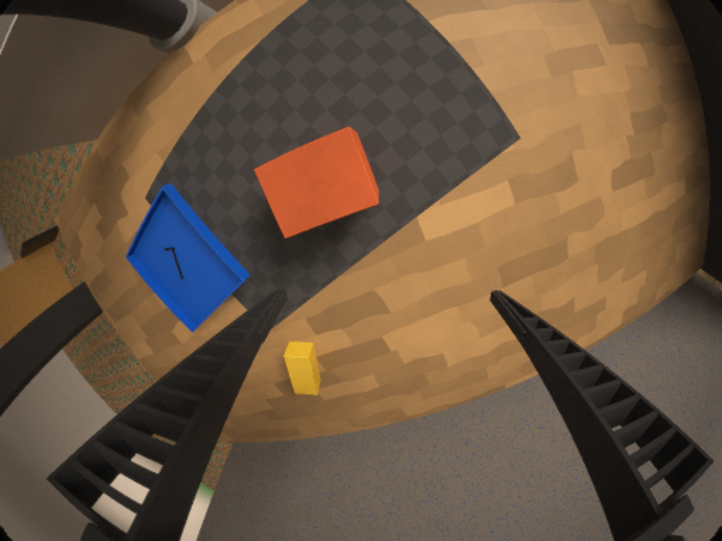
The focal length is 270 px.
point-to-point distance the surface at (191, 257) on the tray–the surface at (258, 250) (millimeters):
120
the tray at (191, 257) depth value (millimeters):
361
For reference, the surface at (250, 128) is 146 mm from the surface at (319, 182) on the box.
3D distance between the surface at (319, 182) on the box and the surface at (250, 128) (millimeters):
146
